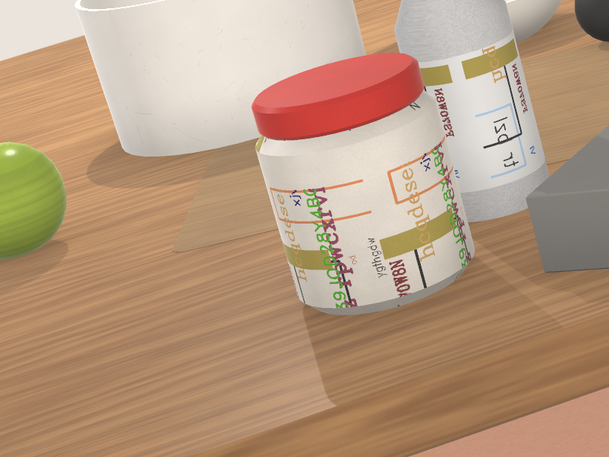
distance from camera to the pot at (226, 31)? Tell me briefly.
Measured from the camera, the pot at (226, 31) is 126.7 cm away.
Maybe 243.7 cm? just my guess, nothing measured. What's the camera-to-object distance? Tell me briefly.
The z-distance from the camera to the pot at (226, 31) is 126.7 cm.
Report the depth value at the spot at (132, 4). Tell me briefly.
The z-distance from the camera to the spot at (132, 4) is 140.4 cm.
